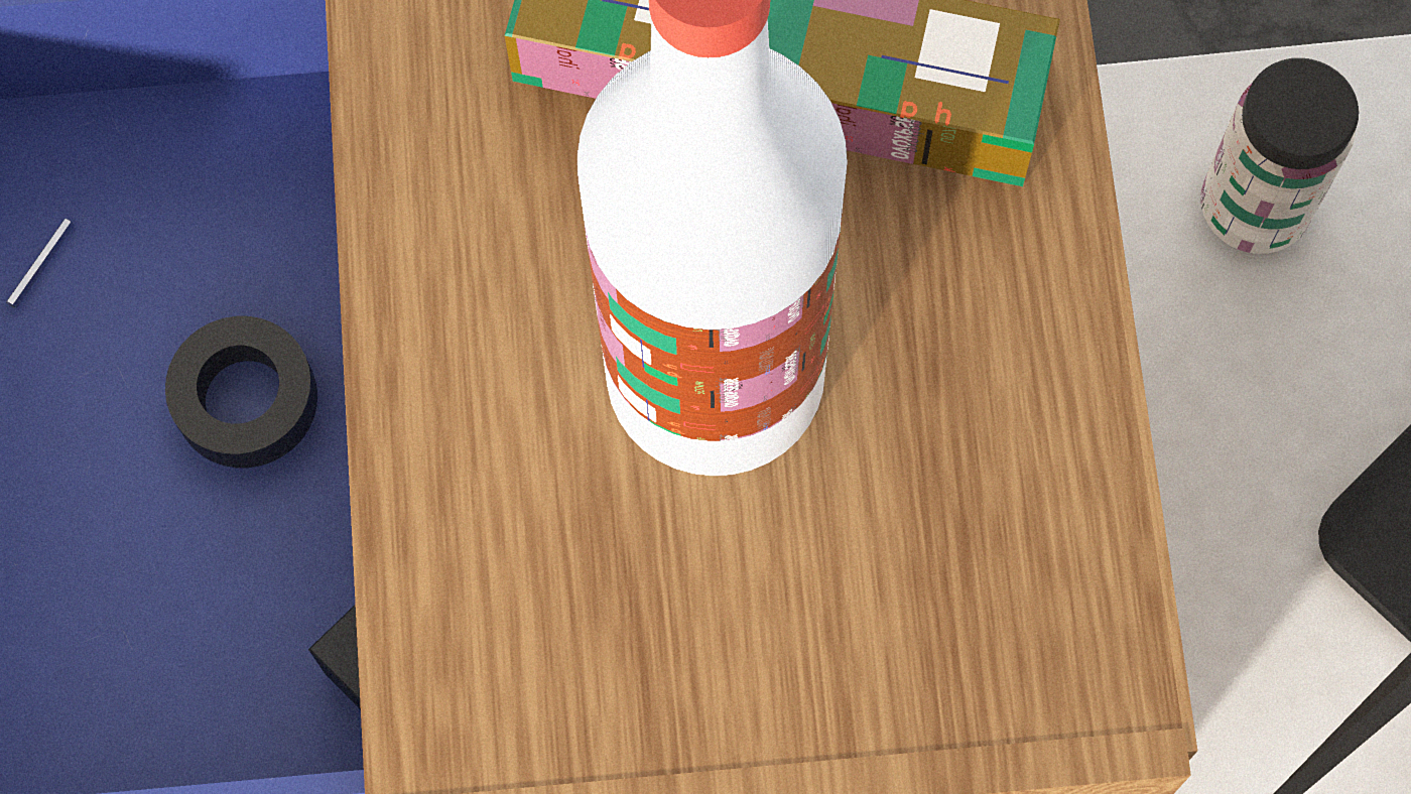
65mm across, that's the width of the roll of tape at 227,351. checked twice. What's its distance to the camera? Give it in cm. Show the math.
Actual span ≈ 6.5 cm (from the question)
Edges: (176, 424), (306, 359)
Span in the image = √((306 - 176)² + (424 - 359)²) = 145 px
Focal length ≈ 2690 px
Depth = focal length · actual span / span in the image = 2690 · 6.5 / 145 = 120.6 cm
